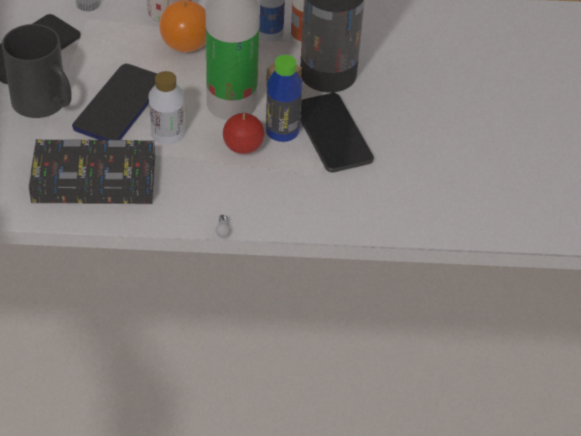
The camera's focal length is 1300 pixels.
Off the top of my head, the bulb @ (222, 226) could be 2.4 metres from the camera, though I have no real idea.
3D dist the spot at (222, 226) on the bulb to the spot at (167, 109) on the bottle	0.2 metres
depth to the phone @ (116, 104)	1.9 metres
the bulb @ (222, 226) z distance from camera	1.8 metres
